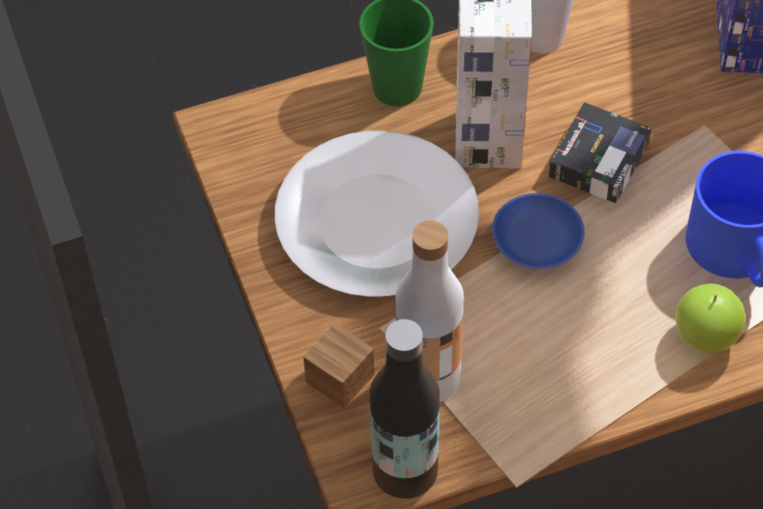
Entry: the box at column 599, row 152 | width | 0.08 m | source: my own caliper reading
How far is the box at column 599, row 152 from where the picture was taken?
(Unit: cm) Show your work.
Real size = 8.0 cm, as given
Edges: (564, 138), (636, 166)
Size in pixels = √((636 - 564)² + (166 - 138)²) = 77 px
Focal length ≈ 1860 px
Depth = focal length × real size / size in pixels = 1860 × 8.0 / 77 = 193.2 cm
